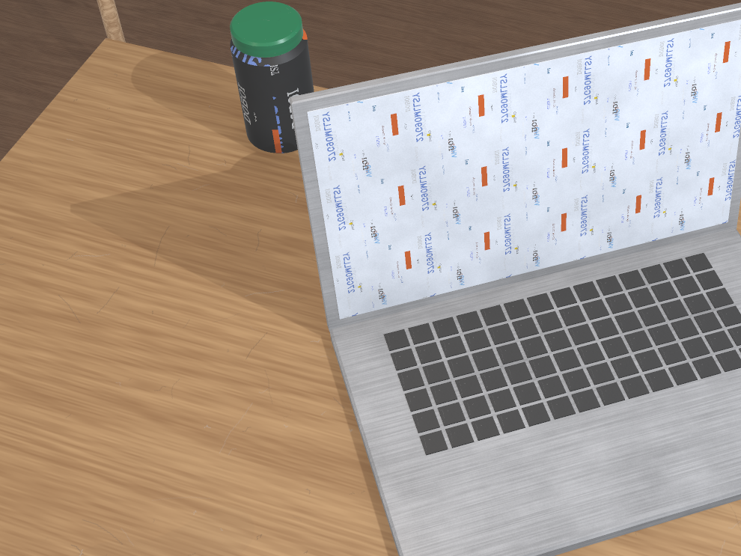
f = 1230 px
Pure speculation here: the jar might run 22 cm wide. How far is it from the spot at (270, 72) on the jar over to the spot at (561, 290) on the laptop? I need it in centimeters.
29.4
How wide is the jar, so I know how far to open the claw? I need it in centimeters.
6.1
